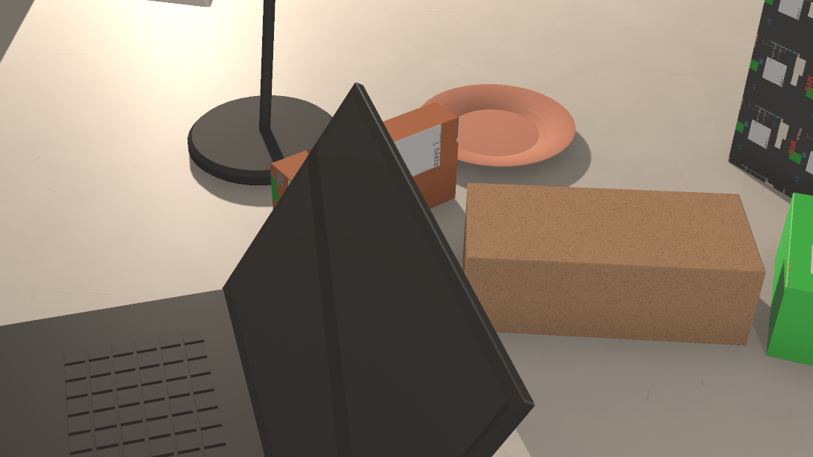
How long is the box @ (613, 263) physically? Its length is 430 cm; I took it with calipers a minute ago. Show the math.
430 cm can't be right, so I'll go by the picture.
Depth ≈ 86.0 cm
Edges: (463, 254), (764, 271)
Size in the image = sqrt((764 - 463)^2 + (271 - 254)^2) = 301 px
Focal length ≈ 1100 px
Physical size = depth * size in the image / focal length = 86.0 * 301 / 1100 = 23.5 cm
